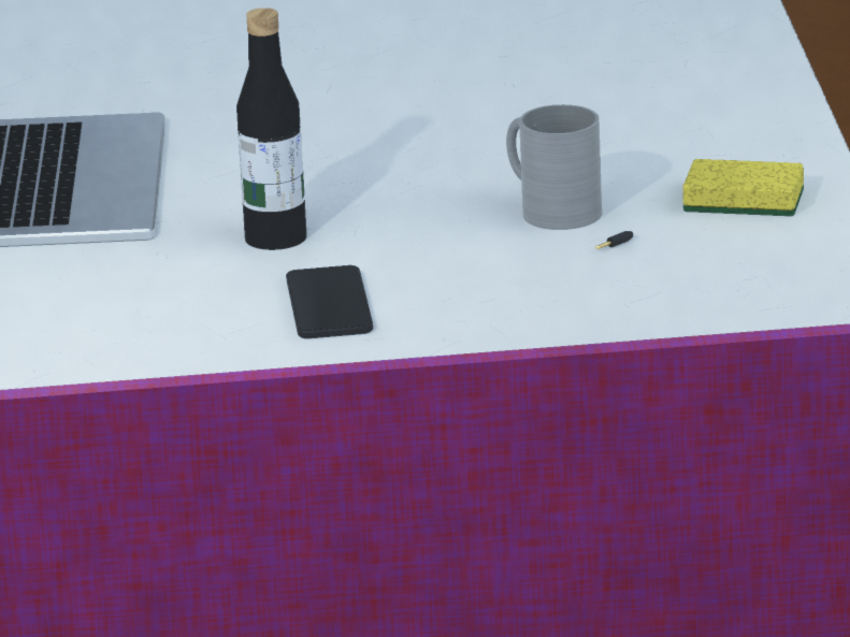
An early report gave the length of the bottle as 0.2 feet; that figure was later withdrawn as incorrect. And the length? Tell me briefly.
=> 0.8 feet, roughly.
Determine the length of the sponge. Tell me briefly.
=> Around 0.4 feet long.
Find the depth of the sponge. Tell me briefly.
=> 15.1 feet, roughly.
